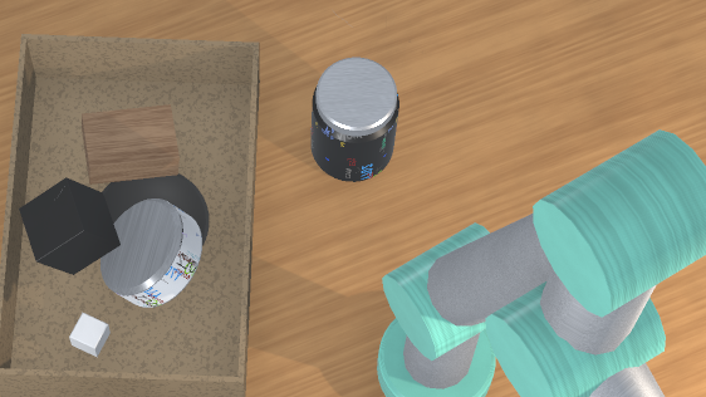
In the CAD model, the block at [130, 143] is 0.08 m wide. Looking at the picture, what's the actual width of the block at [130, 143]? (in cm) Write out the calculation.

True span = 8.0 cm (given)
There's nothing to calculate: the width is 8.0 cm.
